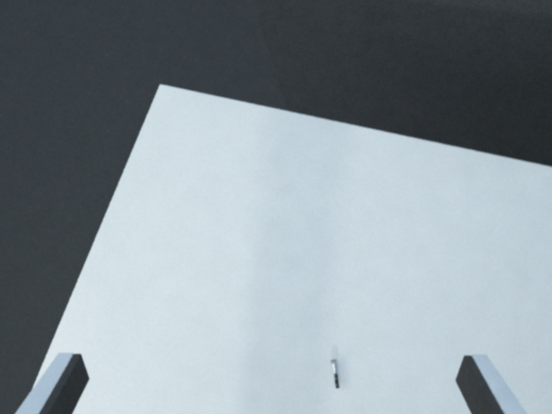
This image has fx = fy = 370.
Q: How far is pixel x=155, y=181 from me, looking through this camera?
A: 429 mm
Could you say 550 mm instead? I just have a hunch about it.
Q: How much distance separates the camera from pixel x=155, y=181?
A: 429 mm
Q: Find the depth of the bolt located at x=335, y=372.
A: 341 mm
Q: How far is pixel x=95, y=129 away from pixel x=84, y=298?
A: 1128 mm
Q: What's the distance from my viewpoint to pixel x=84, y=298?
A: 410 mm
